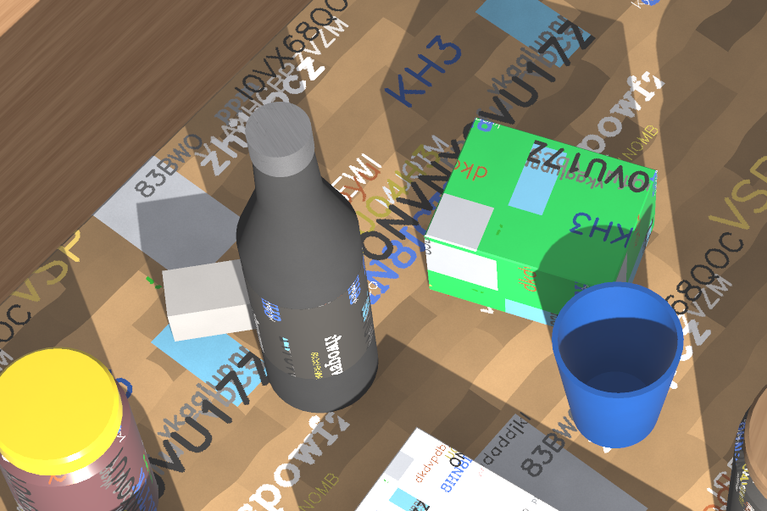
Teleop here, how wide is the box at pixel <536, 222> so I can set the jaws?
I'd say 0.11m.
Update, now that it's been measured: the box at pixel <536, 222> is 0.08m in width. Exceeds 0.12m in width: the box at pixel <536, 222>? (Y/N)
N.
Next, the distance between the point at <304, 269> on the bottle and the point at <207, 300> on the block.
0.1m
